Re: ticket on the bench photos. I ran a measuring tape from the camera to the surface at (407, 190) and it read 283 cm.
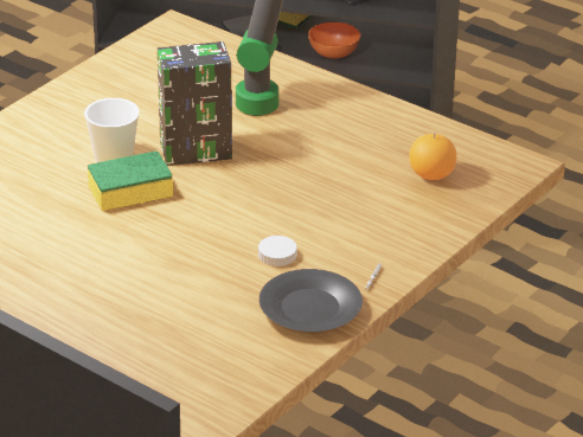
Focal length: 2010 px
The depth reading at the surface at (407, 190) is 283 cm.
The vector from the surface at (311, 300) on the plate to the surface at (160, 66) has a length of 43 cm.
